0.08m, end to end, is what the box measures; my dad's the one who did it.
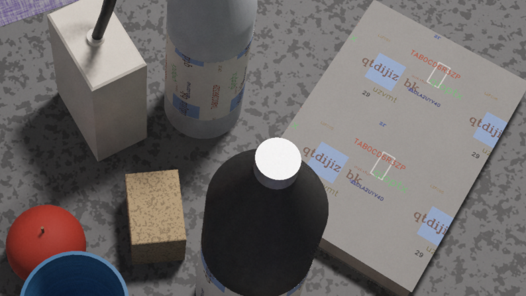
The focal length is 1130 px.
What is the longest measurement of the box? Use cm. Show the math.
Actual span ~ 8.0 cm (as stated)
No estimate is needed, so the answer is 8.0 cm.
